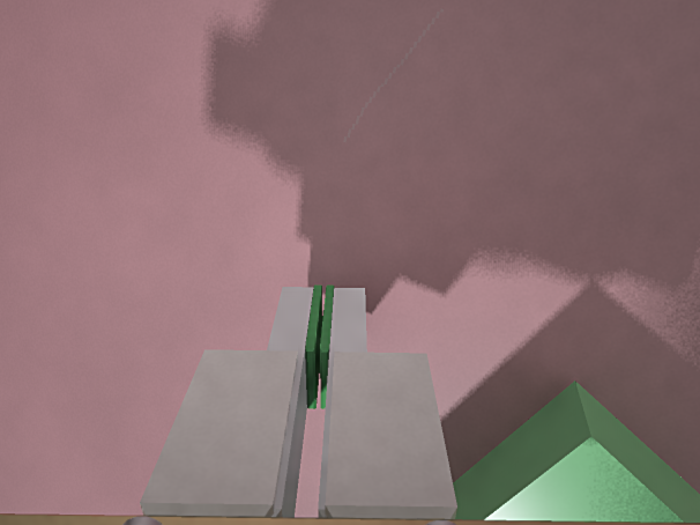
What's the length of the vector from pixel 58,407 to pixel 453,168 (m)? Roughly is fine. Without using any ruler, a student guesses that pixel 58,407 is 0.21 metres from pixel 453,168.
0.15 metres
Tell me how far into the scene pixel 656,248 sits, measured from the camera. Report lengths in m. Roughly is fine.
0.1 metres
